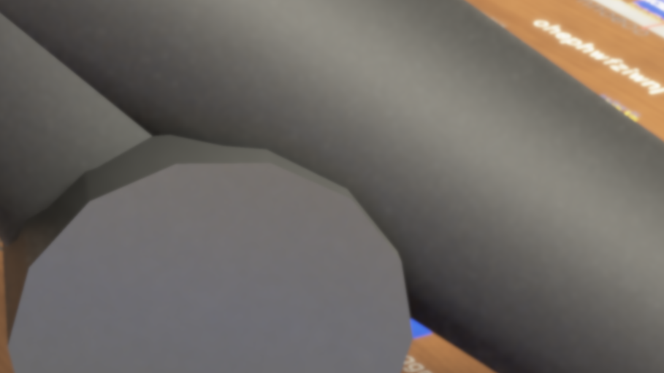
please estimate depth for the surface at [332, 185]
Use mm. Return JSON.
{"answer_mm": 554}
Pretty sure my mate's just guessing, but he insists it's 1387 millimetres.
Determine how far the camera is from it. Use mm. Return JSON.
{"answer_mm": 554}
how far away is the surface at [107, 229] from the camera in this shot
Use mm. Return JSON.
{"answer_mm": 545}
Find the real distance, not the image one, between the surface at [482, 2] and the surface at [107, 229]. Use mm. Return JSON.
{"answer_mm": 663}
